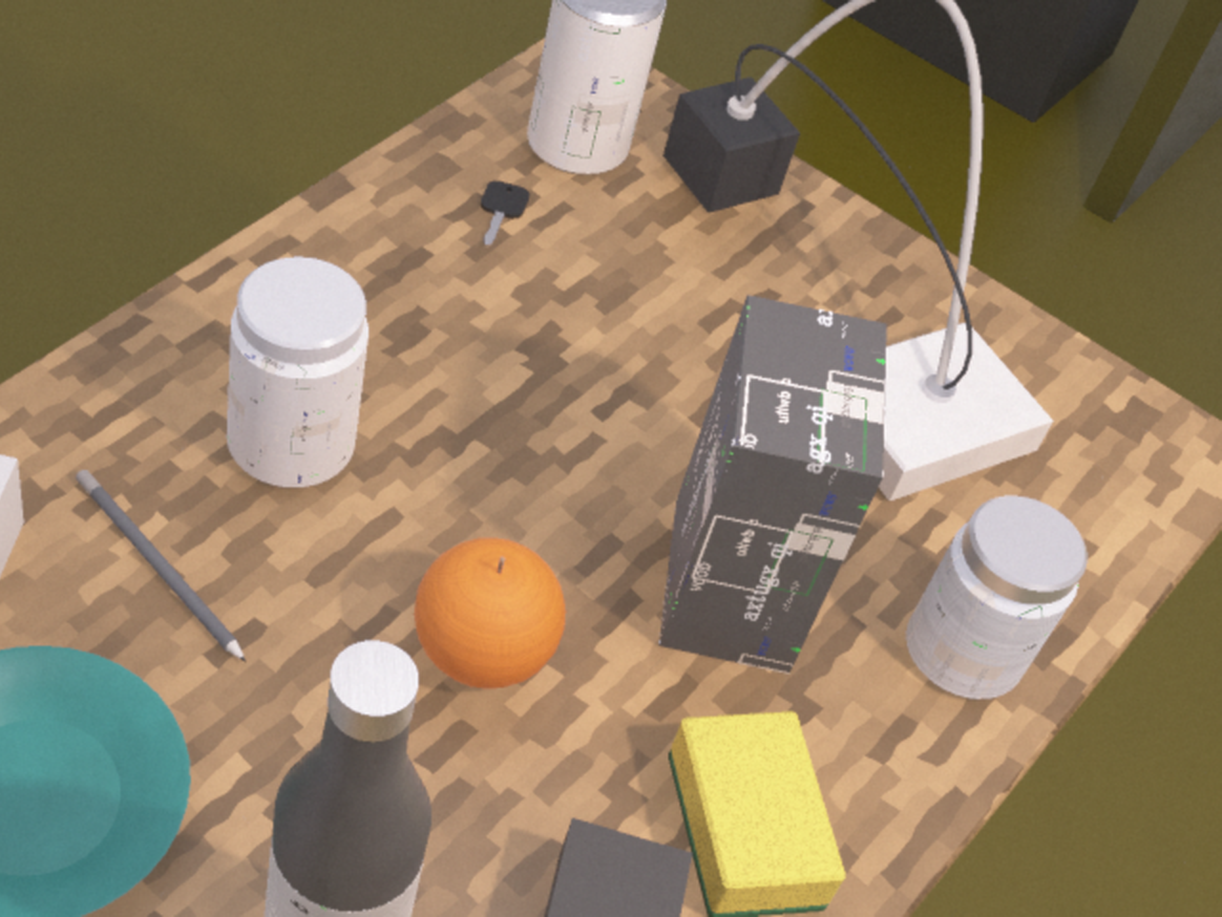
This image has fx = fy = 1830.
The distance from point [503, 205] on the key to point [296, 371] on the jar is 0.277 m.
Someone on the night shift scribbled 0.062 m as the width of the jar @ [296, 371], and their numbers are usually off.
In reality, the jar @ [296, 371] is 0.066 m wide.
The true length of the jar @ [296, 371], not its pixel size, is 0.121 m.
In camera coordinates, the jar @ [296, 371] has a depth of 0.893 m.
